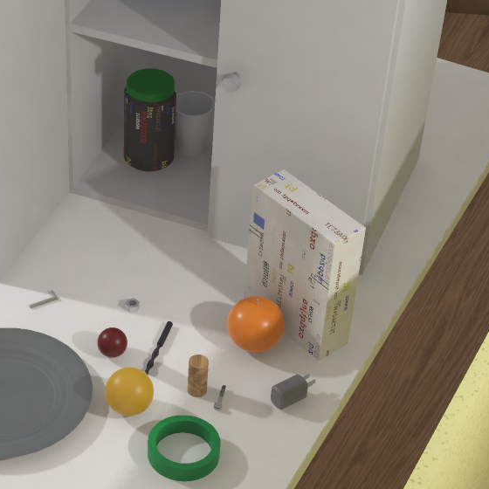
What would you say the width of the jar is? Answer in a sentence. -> Width-wise, the jar comes in at 0.08 metres.
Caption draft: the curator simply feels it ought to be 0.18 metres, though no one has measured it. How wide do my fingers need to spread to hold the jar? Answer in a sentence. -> Width-wise, the jar comes in at 0.08 metres.
